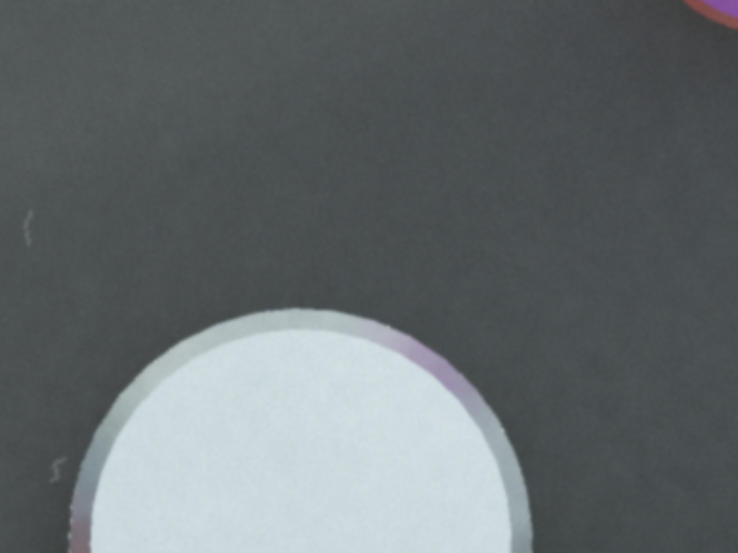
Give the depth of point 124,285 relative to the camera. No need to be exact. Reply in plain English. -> Somewhere near 101 cm.
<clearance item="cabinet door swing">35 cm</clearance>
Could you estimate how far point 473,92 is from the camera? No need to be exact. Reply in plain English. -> 102 cm.
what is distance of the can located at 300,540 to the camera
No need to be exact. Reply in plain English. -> Approximately 98 cm.
